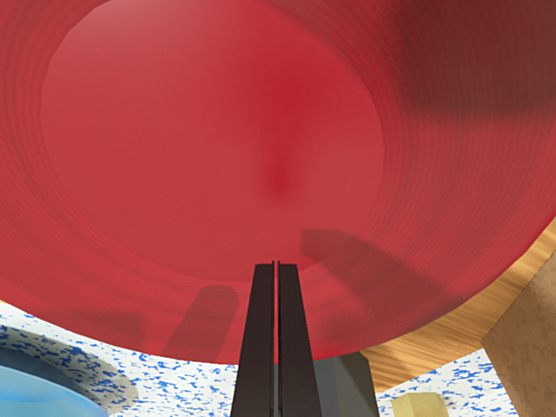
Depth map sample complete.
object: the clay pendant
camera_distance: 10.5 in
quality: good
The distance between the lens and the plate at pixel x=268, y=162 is 3.8 in.
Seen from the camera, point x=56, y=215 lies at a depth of 4.3 in.
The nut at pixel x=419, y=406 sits 9.1 in from the camera.
